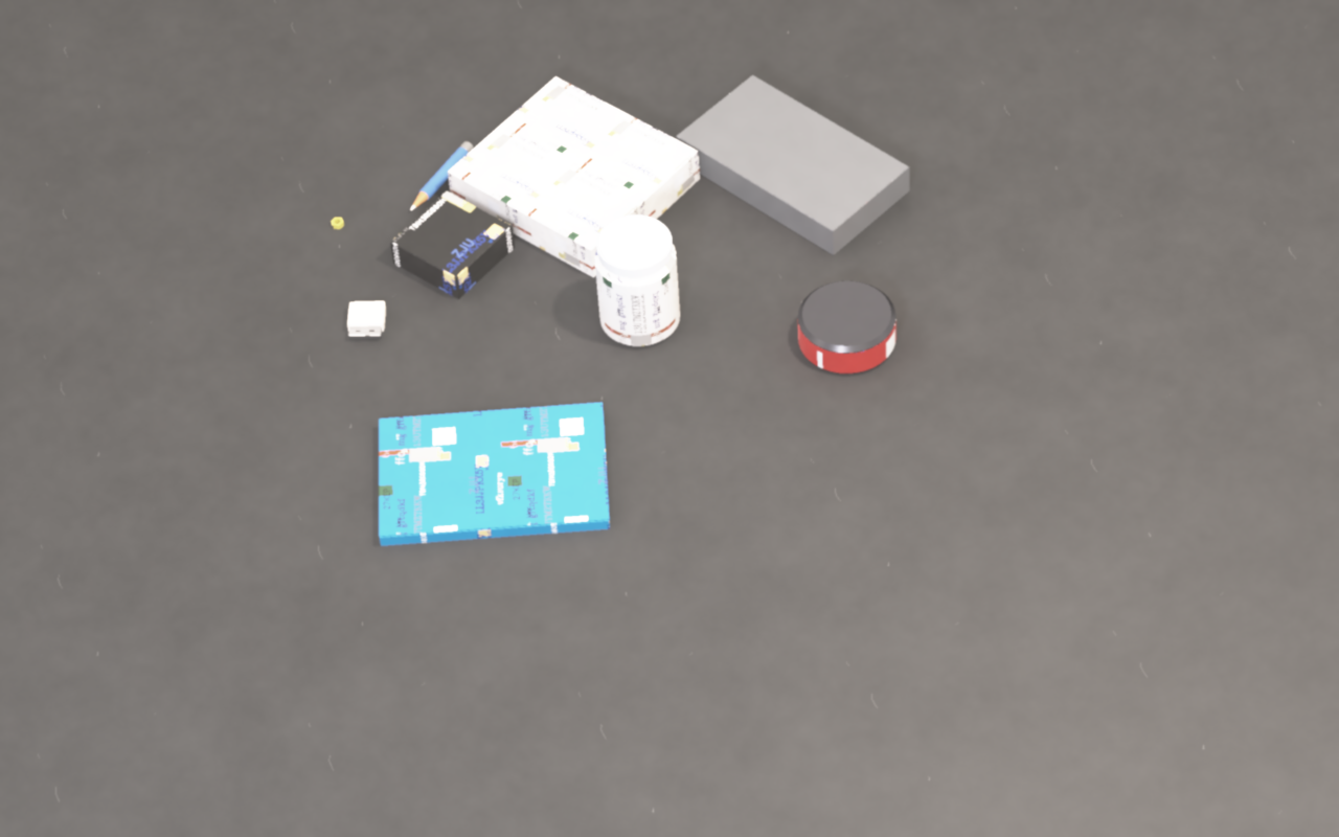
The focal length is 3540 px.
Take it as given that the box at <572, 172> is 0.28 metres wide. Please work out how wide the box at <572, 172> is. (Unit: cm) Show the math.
Real span: about 28.0 cm, as given
Answer: 28.0 cm
